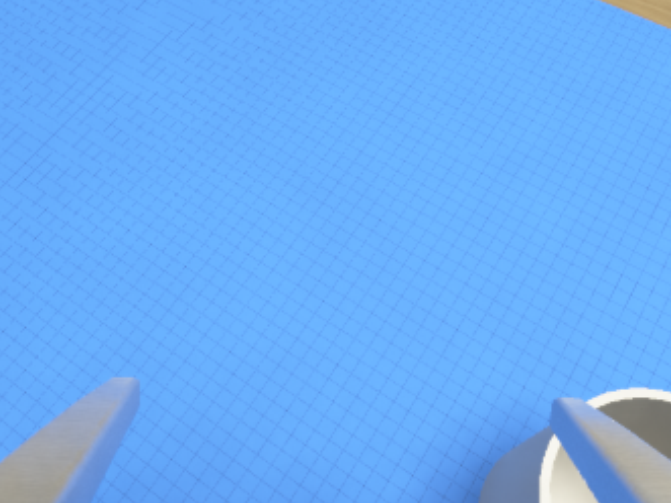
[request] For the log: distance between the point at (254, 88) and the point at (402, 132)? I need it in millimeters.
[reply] 94 millimeters.
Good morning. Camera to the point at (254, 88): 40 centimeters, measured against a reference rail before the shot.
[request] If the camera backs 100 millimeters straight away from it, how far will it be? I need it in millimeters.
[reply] 500 millimeters.
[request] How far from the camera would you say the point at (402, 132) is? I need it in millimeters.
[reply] 386 millimeters.
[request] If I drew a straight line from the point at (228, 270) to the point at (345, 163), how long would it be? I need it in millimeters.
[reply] 92 millimeters.
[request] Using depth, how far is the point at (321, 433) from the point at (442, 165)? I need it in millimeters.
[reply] 164 millimeters.
